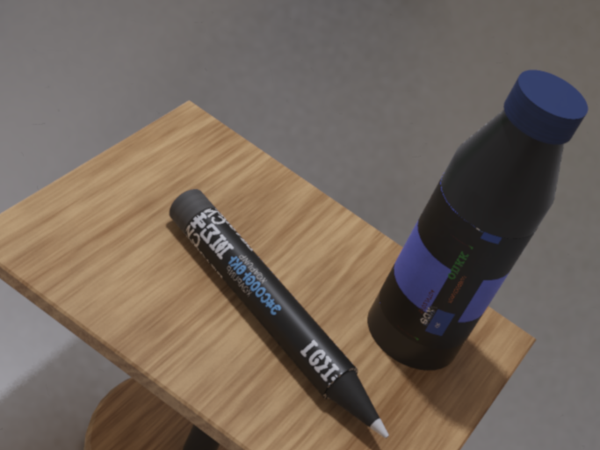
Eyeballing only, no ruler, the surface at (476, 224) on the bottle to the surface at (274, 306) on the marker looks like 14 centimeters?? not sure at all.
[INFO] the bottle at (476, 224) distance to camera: 46.9 centimeters
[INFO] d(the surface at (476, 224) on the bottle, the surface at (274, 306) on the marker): 9.3 centimeters
